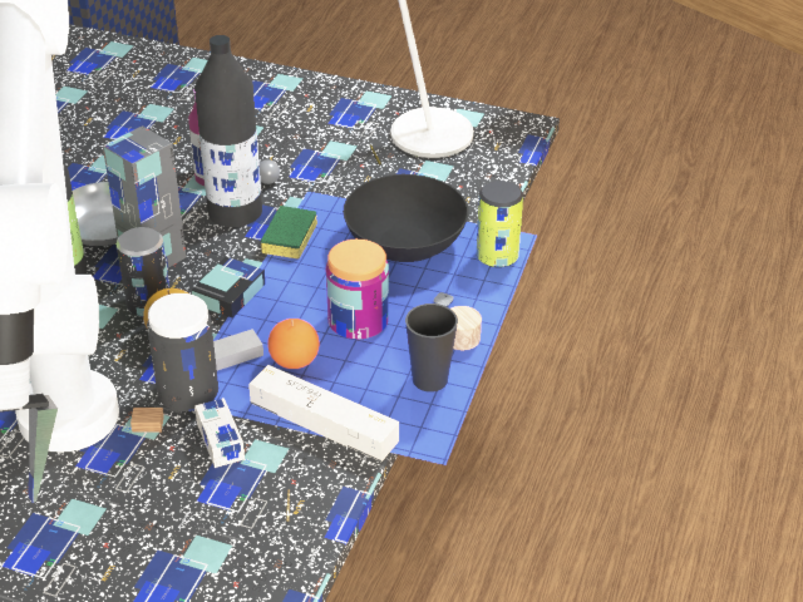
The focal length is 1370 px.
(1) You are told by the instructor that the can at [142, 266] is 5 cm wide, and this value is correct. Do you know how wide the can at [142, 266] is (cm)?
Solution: 5
